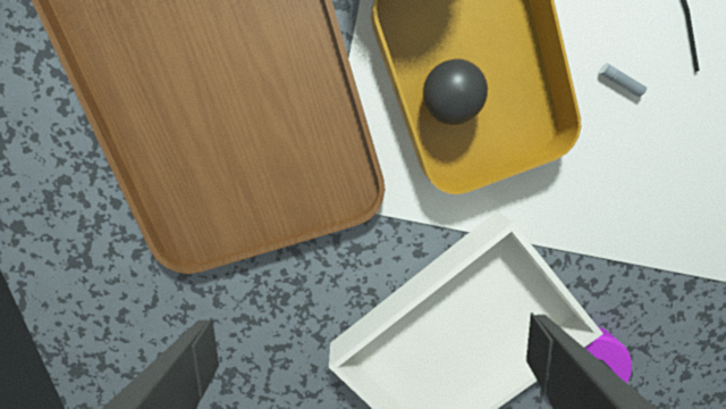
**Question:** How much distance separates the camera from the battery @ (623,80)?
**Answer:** ~368 millimetres

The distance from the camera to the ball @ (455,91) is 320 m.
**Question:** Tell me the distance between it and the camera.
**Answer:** It looks closer to 322 millimetres, so I'd double-check that 320 m.

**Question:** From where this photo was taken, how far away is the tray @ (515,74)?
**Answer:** ~371 millimetres

